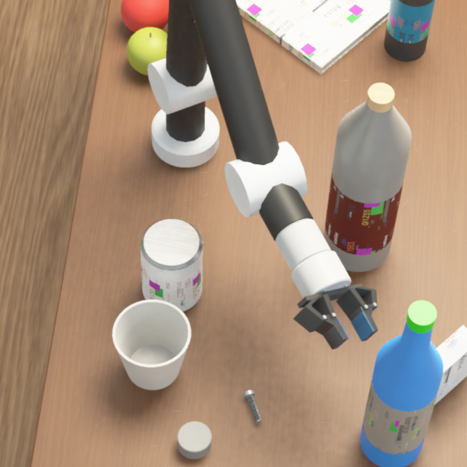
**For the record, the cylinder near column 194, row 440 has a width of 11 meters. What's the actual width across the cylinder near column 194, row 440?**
That 11 meters doesn't fit this picture. I'd estimate 0.04 meters.

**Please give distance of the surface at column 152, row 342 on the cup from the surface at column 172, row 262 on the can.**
0.12 meters

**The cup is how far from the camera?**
1.92 meters

